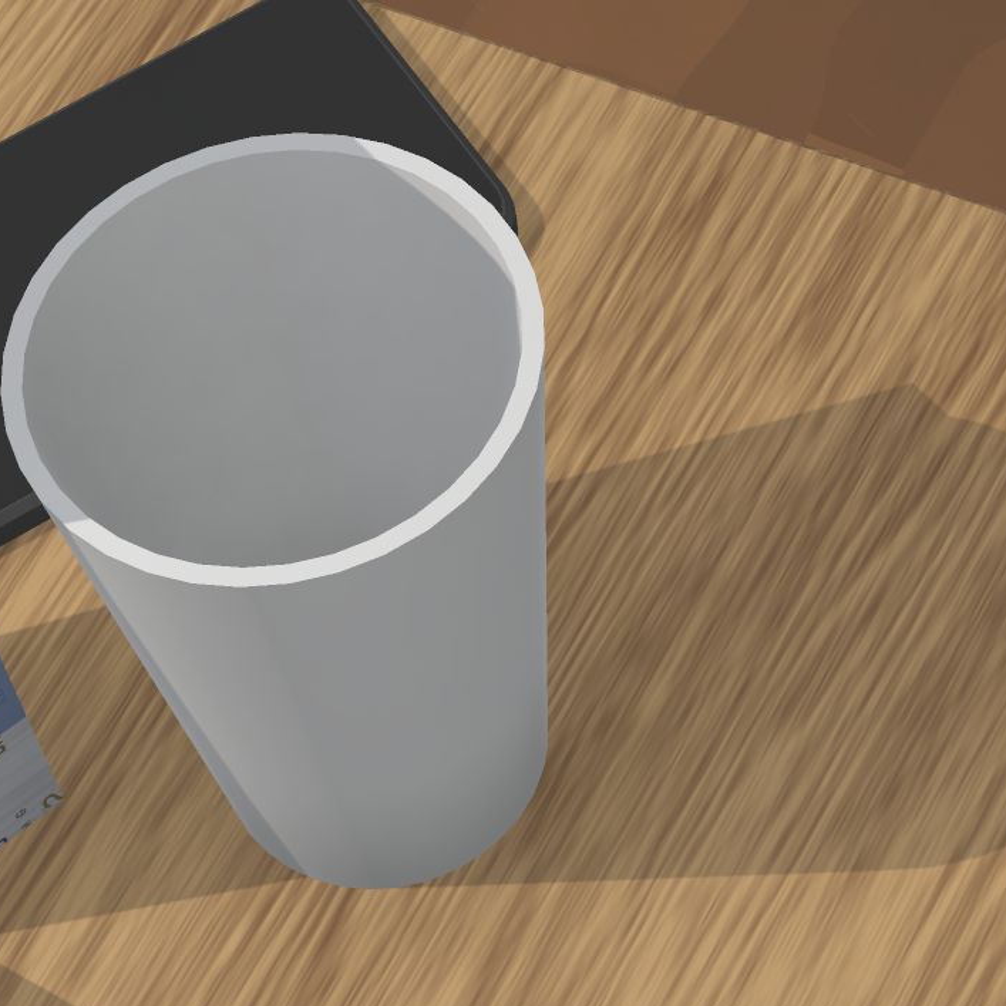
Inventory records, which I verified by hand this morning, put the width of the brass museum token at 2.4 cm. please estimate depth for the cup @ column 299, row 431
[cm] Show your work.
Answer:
True span ≈ 7.1 cm
Endpoints: (48, 513), (545, 508)
Apparent span = sqrt((545 - 48)^2 + (513 - 508)^2) = 497 px
Focal length ≈ 3810 px
Depth = focal length * true span / apparent span = 3810 * 7.1 / 497 = 54.4 cm
